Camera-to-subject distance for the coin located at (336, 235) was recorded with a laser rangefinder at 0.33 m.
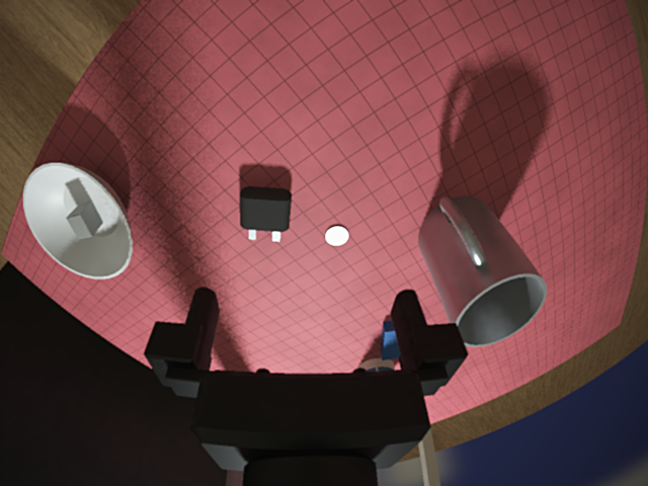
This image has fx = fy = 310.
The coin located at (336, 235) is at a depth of 0.33 m.
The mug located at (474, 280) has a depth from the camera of 0.234 m.
